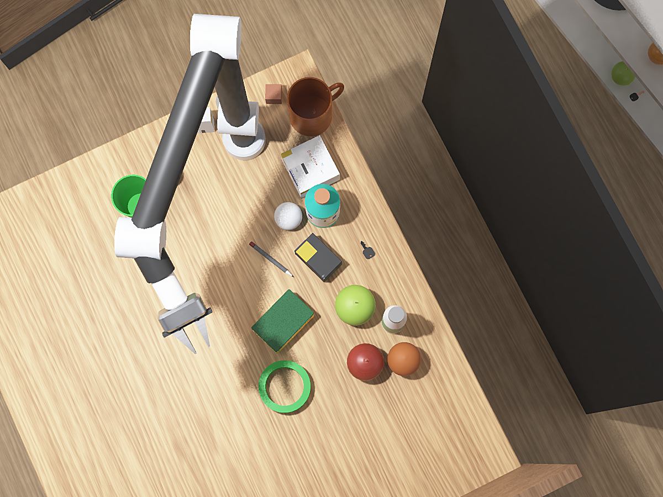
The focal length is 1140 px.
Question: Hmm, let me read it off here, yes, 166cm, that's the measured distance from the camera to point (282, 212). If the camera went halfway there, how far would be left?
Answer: That comes to 83cm.

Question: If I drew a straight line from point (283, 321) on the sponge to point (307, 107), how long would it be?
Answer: 33cm

